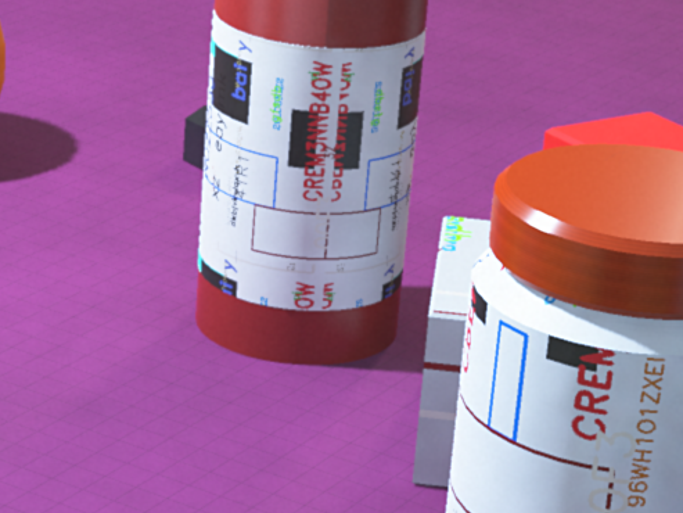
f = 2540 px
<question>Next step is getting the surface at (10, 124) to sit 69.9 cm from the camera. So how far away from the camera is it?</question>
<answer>The depth is 79.3 cm.</answer>
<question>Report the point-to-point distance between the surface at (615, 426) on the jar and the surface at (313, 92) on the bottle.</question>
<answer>Looks like 17.3 cm.</answer>
